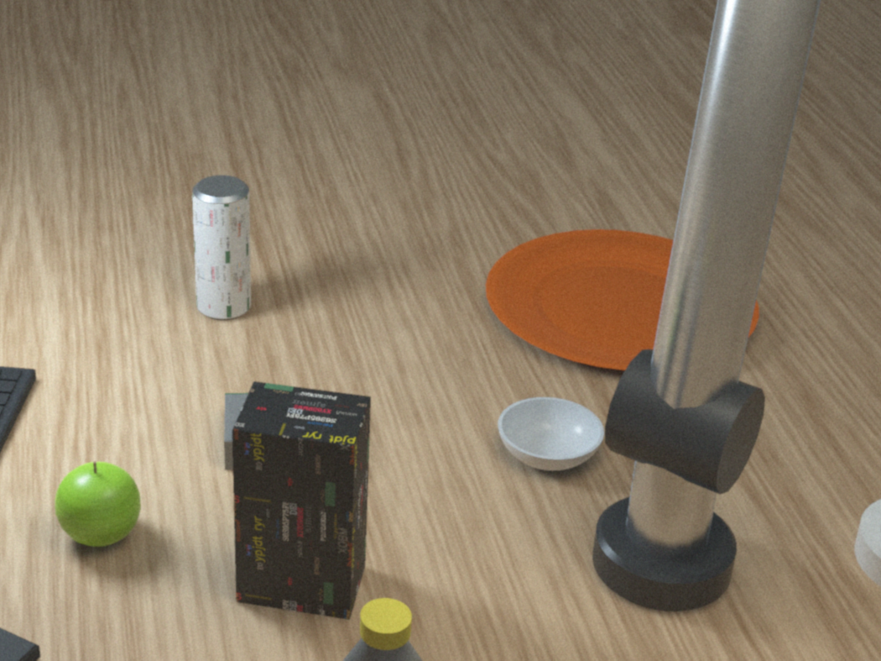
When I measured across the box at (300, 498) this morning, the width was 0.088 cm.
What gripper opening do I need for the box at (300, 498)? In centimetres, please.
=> That 0.088 cm doesn't fit this picture. I'd estimate 9.9 cm.
